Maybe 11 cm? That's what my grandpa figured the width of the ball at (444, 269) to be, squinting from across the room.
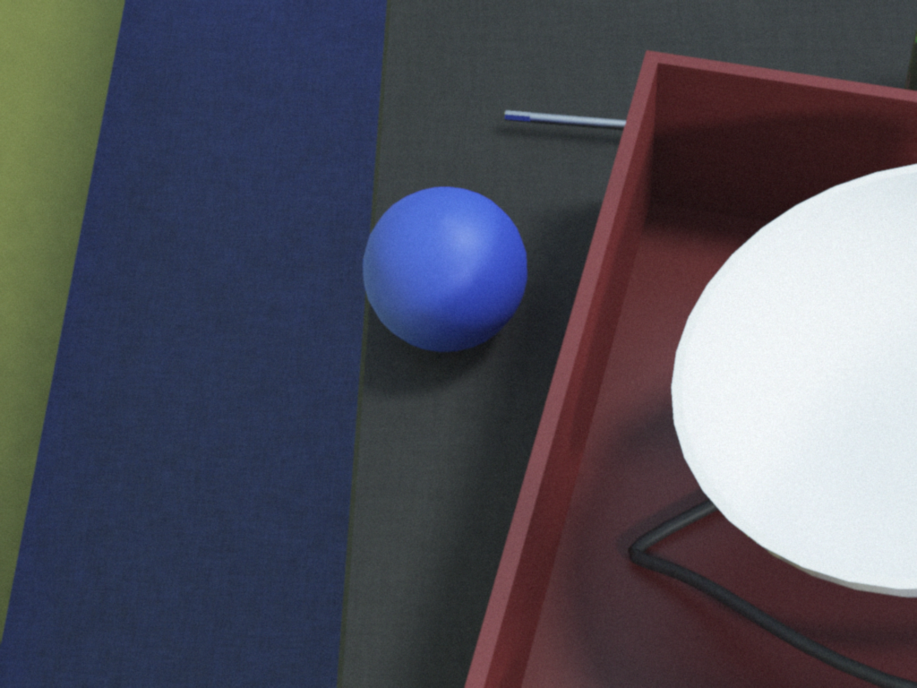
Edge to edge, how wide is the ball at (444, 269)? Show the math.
Distance from the camera ≈ 64.0 cm
Edges: (386, 211), (502, 327)
Span in pixels = √((502 - 386)² + (327 - 211)²) = 164 px
Focal length ≈ 1890 px
Actual span = distance from the camera × span in pixels / focal length = 64.0 × 164 / 1890 = 5.6 cm
